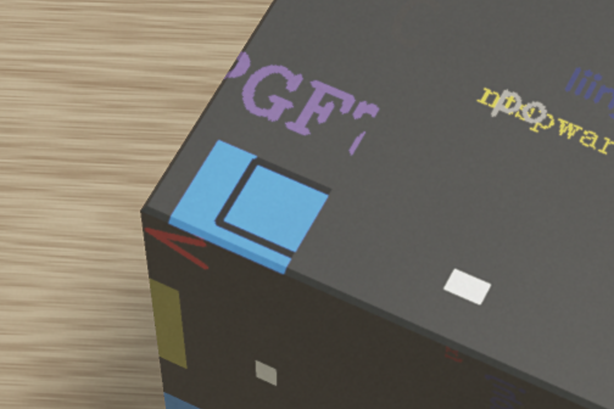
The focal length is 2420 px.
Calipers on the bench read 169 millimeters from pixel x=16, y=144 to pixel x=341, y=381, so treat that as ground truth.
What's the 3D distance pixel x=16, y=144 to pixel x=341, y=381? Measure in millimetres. 169 millimeters
